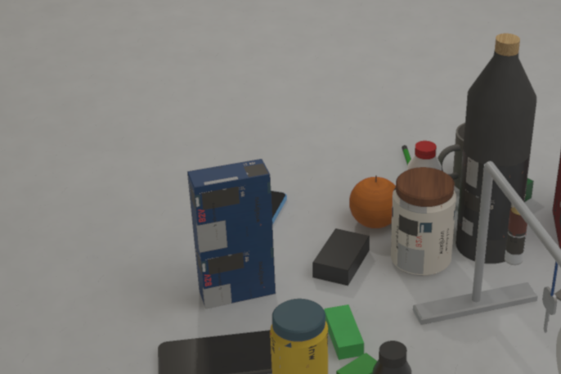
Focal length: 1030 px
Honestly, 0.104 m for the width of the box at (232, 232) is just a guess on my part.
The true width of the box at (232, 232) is 0.095 m.
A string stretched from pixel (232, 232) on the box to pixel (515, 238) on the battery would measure 0.344 m.
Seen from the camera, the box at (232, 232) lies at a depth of 1.242 m.
